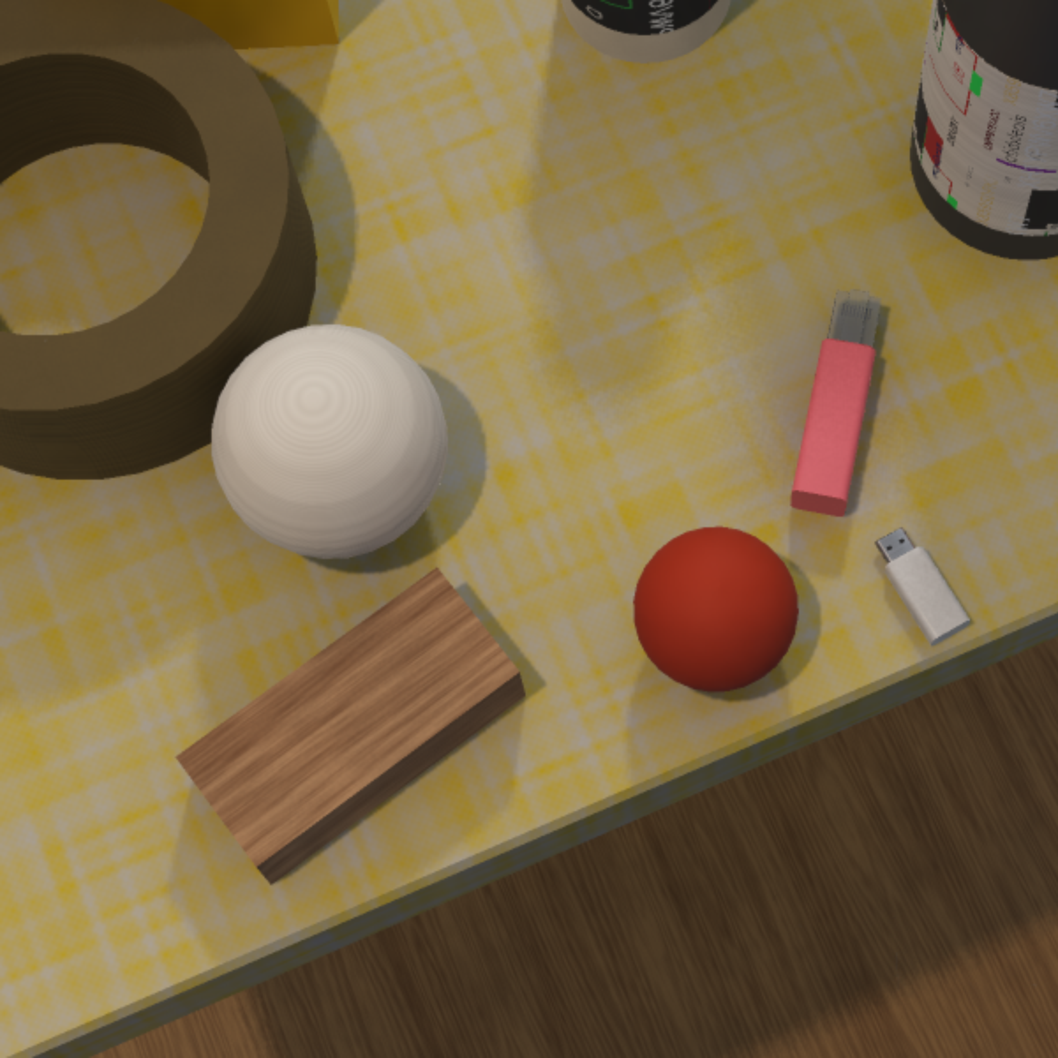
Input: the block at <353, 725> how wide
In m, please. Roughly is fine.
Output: I'd say 0.04 m.
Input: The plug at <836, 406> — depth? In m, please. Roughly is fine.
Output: 0.64 m or so.
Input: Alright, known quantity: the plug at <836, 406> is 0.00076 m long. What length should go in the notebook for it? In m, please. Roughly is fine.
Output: Roughly 0.06 m. The 0.00076 m figure must have the wrong number or unit.
